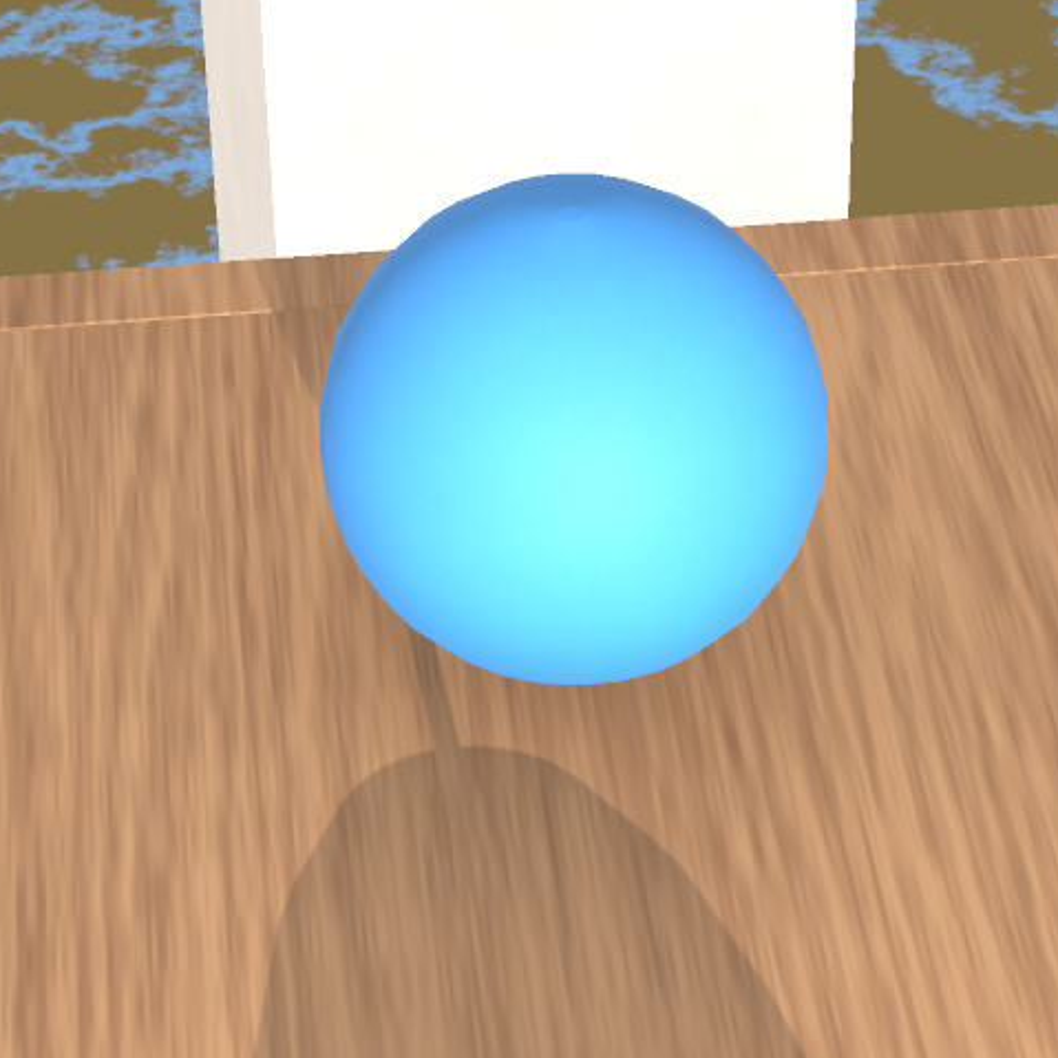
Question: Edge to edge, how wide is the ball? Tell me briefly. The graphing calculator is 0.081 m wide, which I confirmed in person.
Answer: Looks like 0.065 m.

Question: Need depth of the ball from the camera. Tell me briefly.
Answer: About 0.52 m from the camera.

